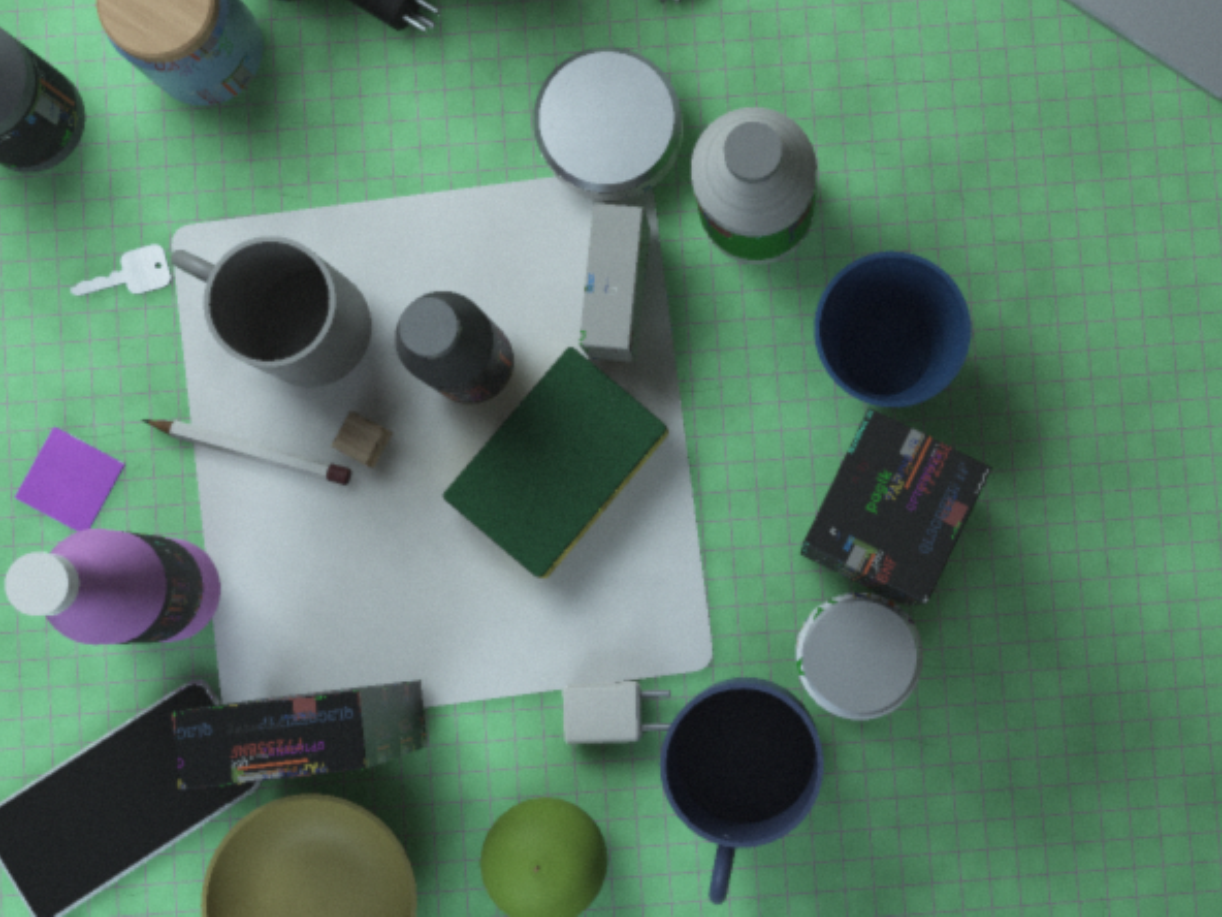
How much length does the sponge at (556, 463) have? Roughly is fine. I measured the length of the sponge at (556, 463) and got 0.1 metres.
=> 0.1 metres
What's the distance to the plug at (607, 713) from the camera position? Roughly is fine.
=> 1.1 metres
